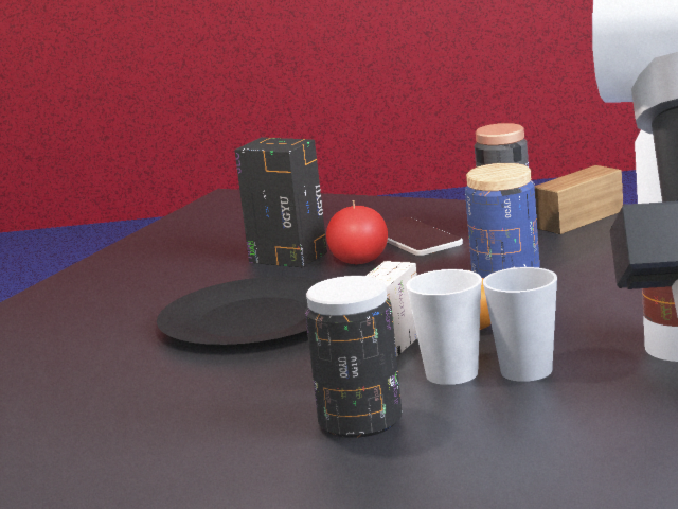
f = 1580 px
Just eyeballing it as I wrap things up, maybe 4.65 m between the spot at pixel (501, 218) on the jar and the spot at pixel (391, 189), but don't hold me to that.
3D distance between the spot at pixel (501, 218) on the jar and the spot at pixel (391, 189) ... 3.33 m
